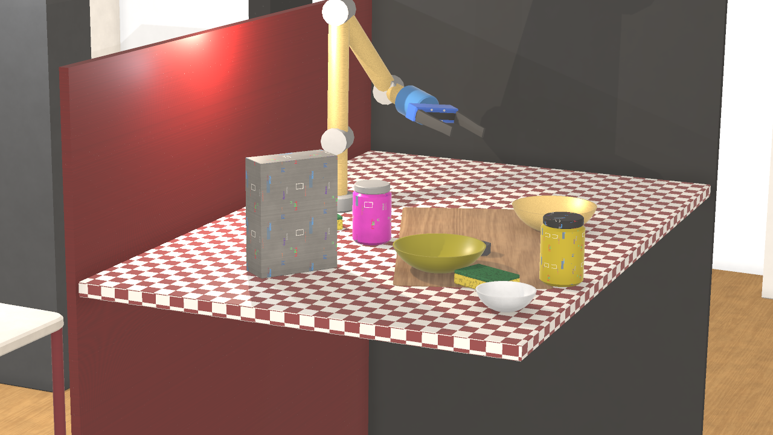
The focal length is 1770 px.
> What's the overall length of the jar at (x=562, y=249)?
0.14m
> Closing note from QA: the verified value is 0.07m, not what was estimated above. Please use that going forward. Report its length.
0.07m
